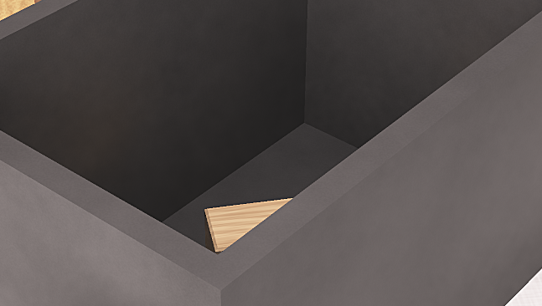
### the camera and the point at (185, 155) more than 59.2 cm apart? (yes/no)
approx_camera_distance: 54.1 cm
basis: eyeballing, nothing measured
yes

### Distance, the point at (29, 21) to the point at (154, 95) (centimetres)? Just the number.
10.9

